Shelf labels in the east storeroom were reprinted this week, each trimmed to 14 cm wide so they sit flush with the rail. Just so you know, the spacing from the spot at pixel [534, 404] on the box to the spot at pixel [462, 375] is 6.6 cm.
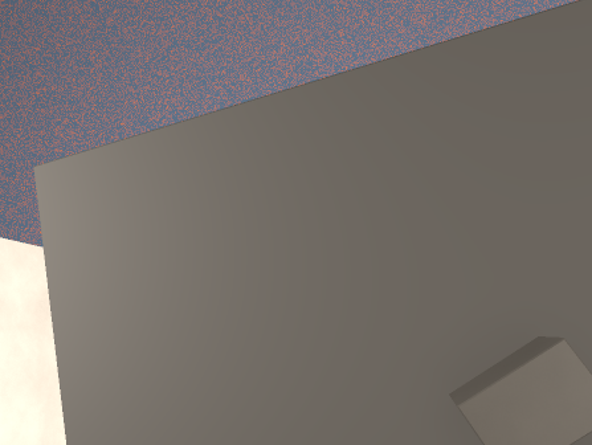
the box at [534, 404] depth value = 26.7 cm
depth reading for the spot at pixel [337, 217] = 37.1 cm
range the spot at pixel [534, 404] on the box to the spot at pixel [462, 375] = 6.6 cm
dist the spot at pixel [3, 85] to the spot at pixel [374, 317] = 155.5 cm
